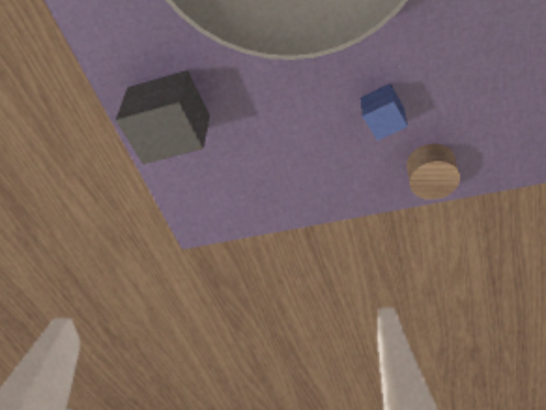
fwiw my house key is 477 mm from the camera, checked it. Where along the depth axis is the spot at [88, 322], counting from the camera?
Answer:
2128 mm.
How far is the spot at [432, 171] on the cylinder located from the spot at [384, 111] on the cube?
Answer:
I get 69 mm.
